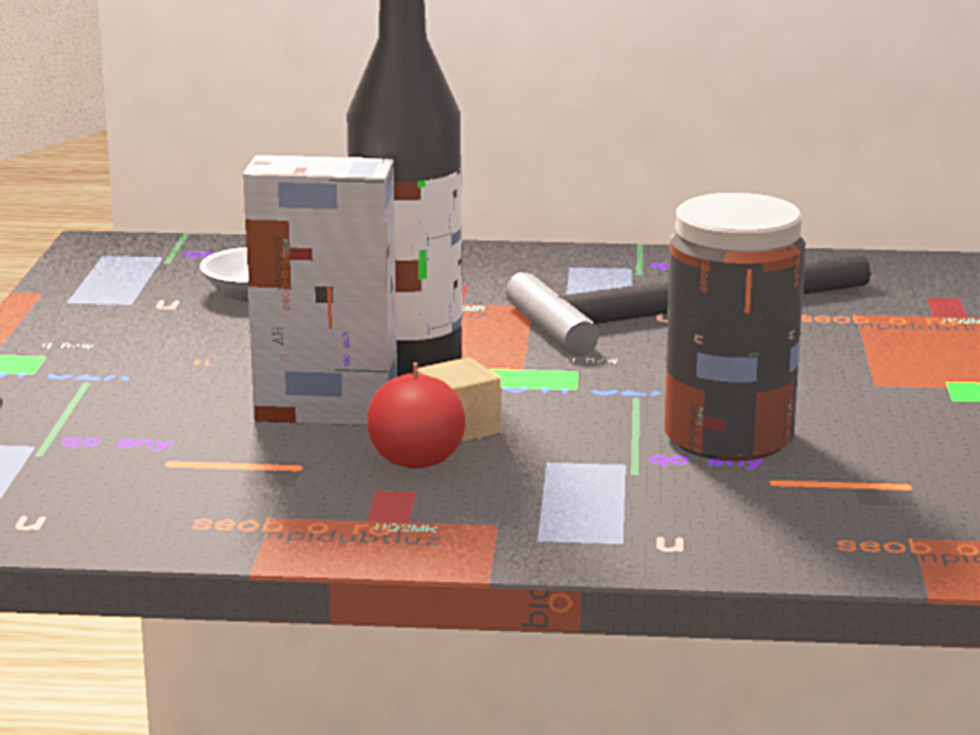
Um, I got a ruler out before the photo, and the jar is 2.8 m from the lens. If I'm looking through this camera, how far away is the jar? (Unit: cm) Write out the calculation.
Depth = 280.0 cm (from the question)
There's nothing to calculate: the depth is 280.0 cm.
